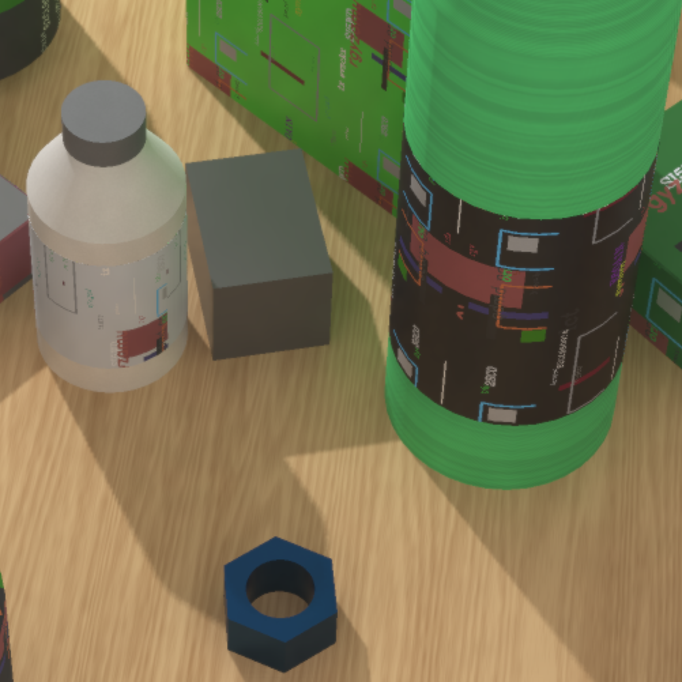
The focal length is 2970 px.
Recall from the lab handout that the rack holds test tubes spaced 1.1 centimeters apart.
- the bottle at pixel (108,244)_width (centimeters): 6
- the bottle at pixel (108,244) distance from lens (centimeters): 106
